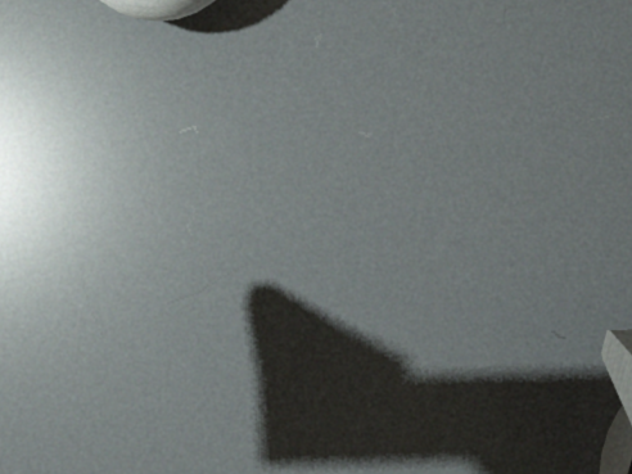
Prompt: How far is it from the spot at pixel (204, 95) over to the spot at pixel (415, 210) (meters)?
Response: ~0.064 m.

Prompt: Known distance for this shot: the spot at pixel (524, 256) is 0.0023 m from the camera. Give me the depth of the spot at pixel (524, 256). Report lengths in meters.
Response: That 0.0023 m doesn't fit this picture. I'd estimate 0.204 m.

